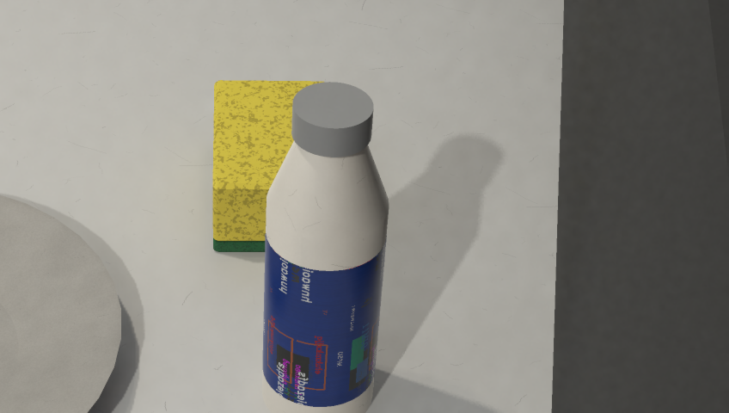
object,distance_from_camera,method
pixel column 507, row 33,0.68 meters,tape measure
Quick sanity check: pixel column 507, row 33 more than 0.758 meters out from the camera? No
